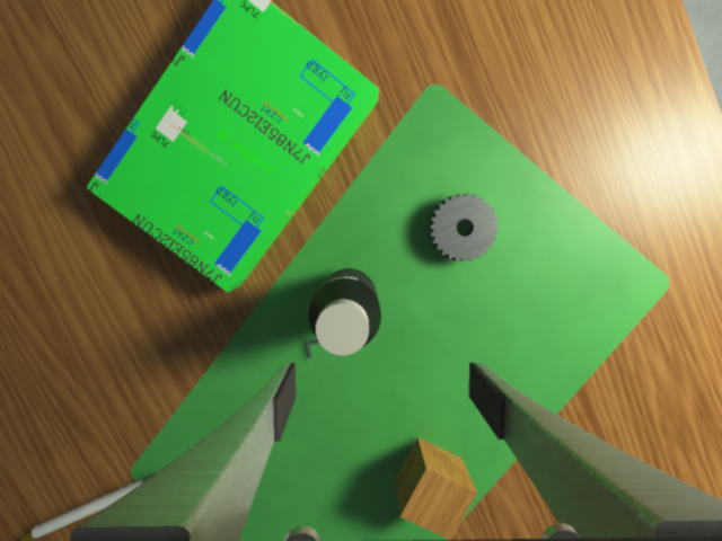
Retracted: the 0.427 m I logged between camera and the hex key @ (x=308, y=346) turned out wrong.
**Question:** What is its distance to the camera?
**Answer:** I'd estimate 0.322 m.

